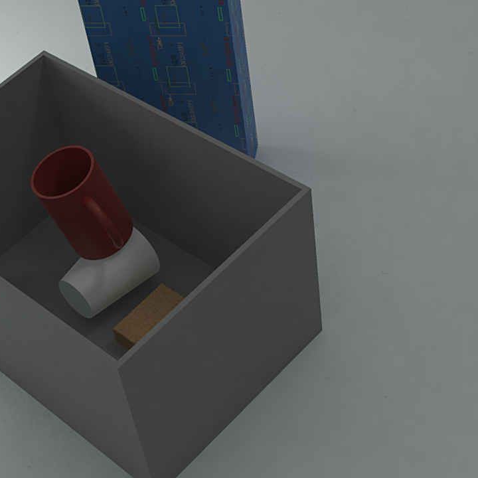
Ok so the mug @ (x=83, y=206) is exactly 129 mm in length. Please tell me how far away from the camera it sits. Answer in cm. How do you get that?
Physical size ≈ 12.9 cm (given)
Edge pixels: (50, 153), (115, 252)
Size in the image = √((115 − 50)² + (252 − 153)²) = 118 px
Focal length ≈ 1130 px
Depth = focal length × physical size / size in the image = 1130 × 12.9 / 118 = 123.5 cm
